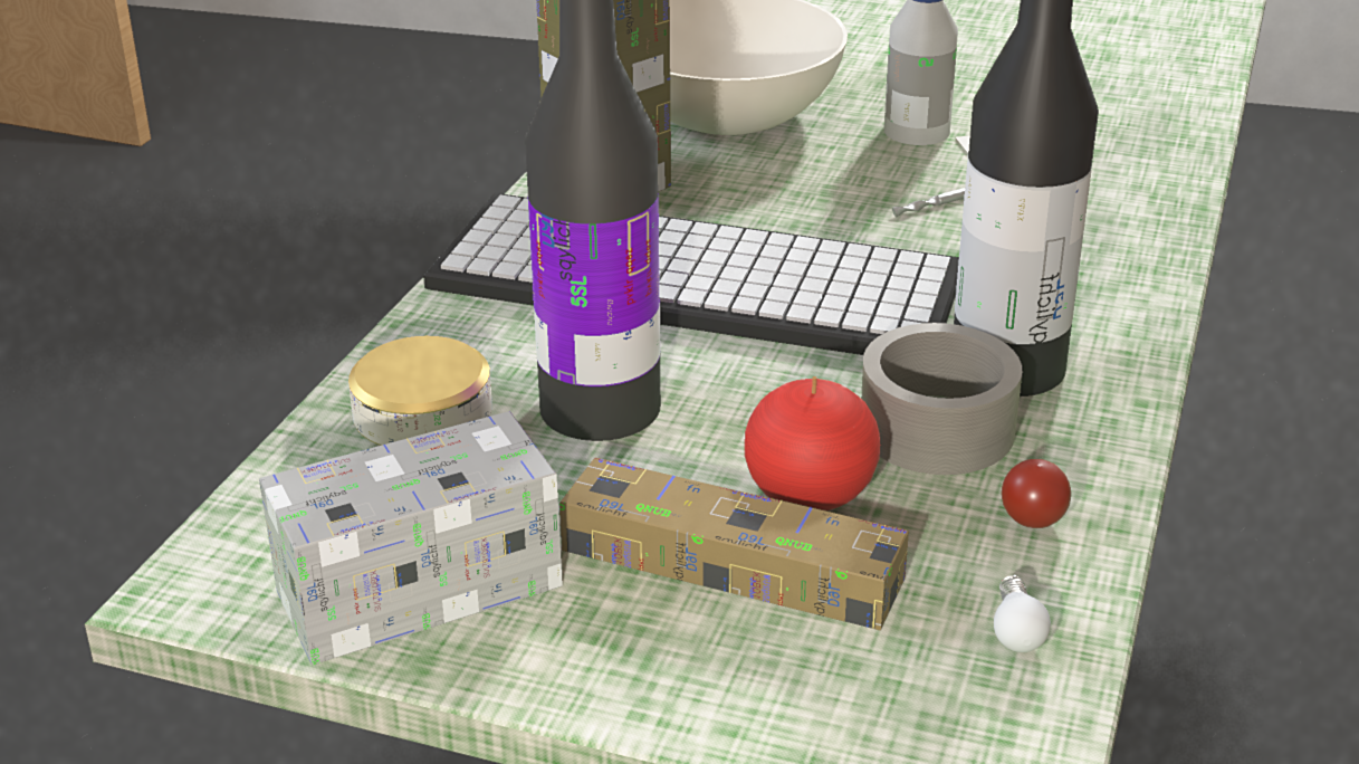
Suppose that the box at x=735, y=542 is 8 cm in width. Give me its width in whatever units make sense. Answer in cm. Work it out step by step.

Actual size ≈ 8.0 cm (given)
No estimate is needed, so the answer is 8.0 cm.
